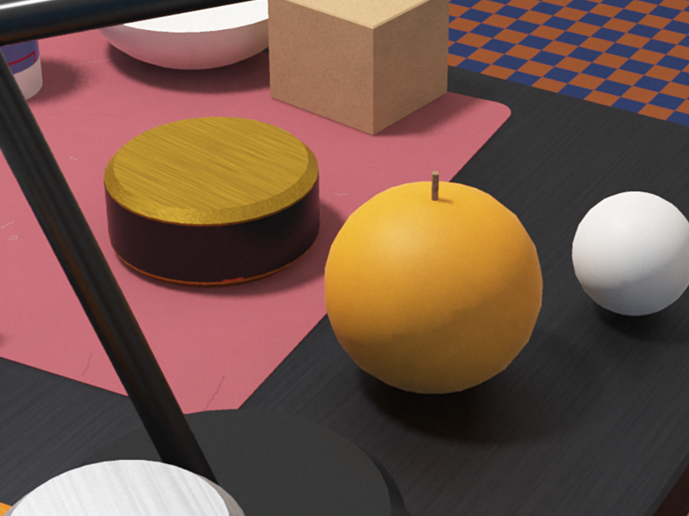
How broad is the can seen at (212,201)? 8.3 cm
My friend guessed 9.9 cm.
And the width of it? 8.3 cm
